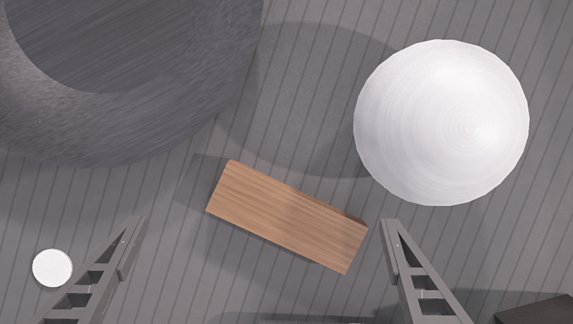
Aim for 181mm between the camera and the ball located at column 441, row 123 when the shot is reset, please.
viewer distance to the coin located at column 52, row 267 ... 219mm.
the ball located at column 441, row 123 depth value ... 147mm.
